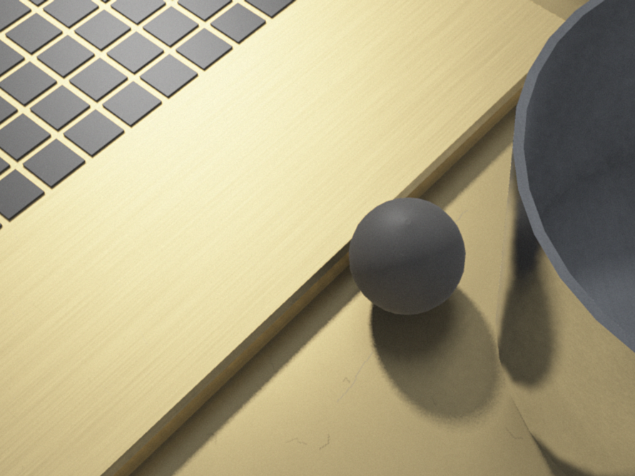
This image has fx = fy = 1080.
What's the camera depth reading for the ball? 34.9 cm
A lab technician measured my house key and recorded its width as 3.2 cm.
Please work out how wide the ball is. 3.9 cm
